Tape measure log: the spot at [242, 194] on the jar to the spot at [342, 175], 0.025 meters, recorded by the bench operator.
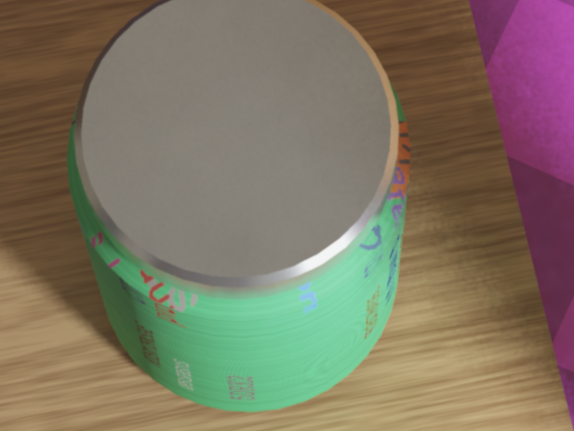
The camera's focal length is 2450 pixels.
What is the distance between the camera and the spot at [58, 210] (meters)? 0.727
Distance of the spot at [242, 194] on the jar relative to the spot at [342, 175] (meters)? 0.025
